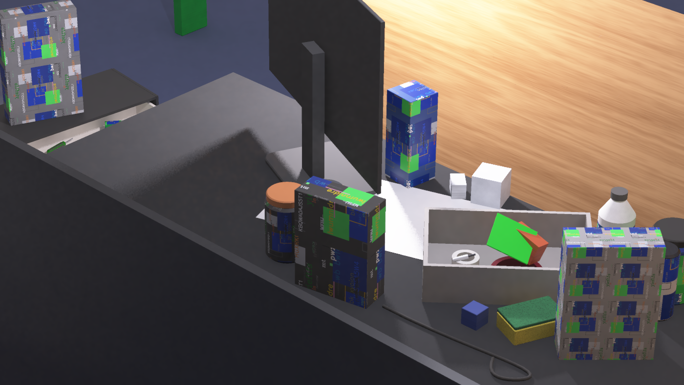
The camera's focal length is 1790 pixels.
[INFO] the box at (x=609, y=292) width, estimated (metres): 0.17
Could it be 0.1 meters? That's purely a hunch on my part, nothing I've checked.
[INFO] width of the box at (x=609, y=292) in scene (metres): 0.17
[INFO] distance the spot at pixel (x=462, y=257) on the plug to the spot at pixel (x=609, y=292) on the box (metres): 0.36
